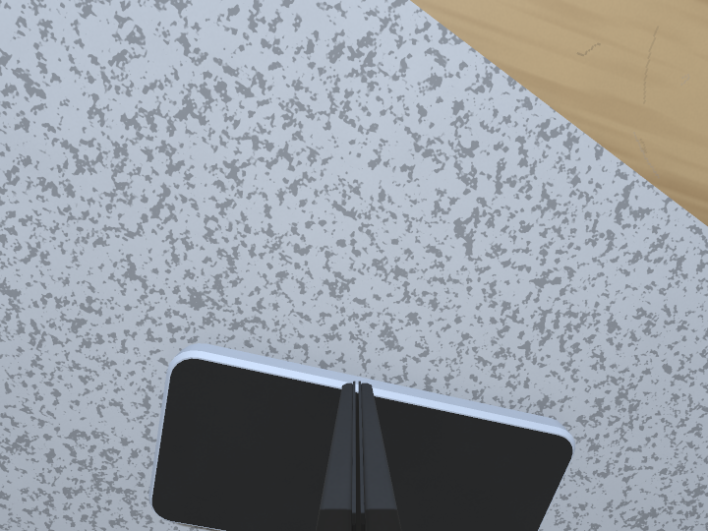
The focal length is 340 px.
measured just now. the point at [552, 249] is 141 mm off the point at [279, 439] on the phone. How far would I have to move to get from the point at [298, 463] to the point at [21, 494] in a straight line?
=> 137 mm
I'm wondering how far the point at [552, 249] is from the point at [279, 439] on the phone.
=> According to the information above, 141 mm.
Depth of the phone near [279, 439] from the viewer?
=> 148 mm.
